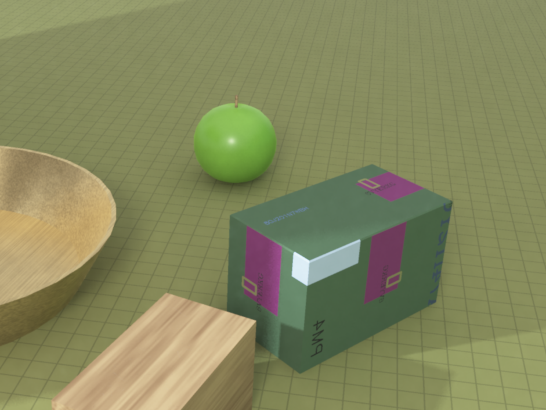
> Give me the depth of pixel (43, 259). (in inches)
23.5 in
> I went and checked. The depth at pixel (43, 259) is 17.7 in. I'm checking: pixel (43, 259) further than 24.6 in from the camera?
Nope
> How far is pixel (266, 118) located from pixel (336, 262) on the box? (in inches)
7.5 in
